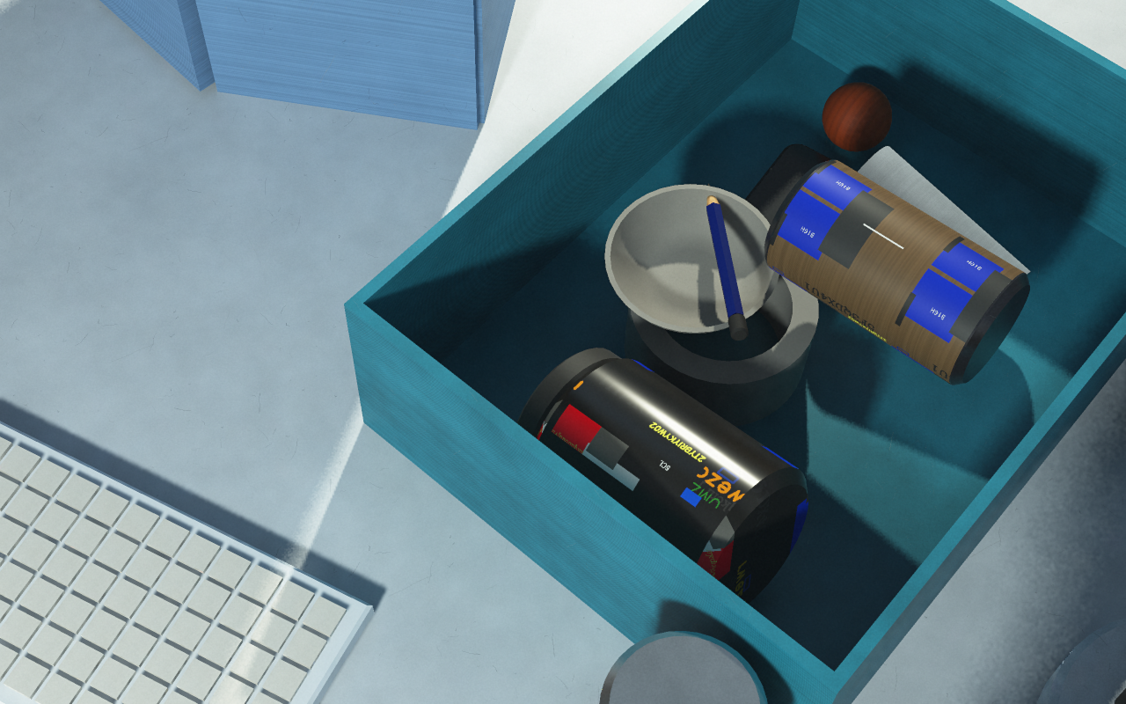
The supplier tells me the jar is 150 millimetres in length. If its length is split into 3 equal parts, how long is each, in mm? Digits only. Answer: 50
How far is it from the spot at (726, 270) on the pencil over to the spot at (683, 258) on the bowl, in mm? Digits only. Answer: 56
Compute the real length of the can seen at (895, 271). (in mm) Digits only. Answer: 131
